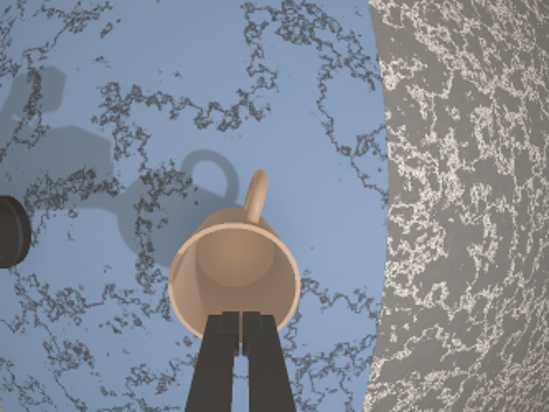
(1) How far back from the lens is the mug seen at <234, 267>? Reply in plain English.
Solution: It's 28.6 cm away.
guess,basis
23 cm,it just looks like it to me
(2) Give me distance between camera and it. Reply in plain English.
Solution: That's 28.6 cm.
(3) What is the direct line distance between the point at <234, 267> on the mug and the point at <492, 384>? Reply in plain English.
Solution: It comes to 250 cm.
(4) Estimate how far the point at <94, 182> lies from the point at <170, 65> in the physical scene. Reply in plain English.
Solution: About 14.5 cm, straight-line.
